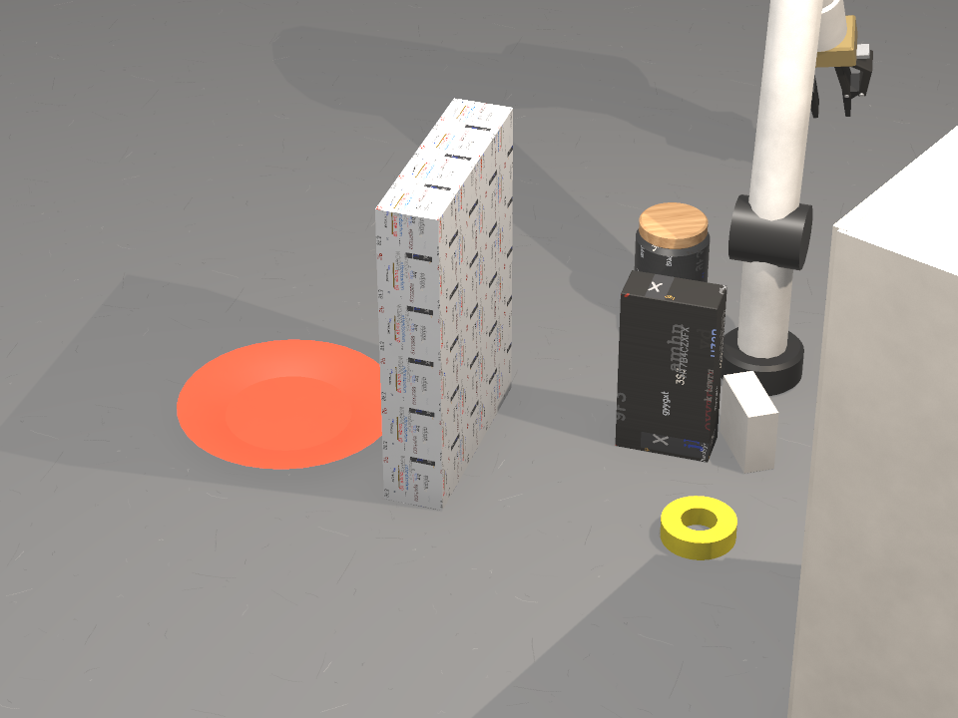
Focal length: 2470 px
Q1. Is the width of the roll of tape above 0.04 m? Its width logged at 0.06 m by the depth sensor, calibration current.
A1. Yes

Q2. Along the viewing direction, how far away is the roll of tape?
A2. ~1.98 m

